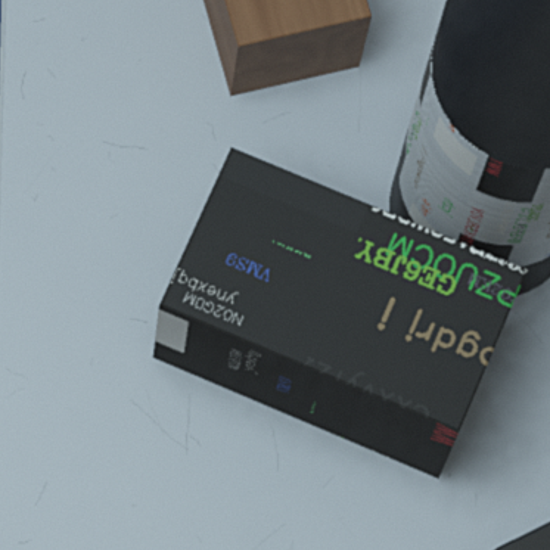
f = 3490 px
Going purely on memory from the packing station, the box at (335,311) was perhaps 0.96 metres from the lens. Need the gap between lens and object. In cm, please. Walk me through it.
True span: about 12.0 cm
Endpoints: (185, 248), (482, 374)
Span in pixels = sqrt((482 - 185)^2 + (374 - 248)^2) = 323 px
Distance from the camera = focal length * true span / span in pixels = 3490 * 12.0 / 323 = 129.7 cm
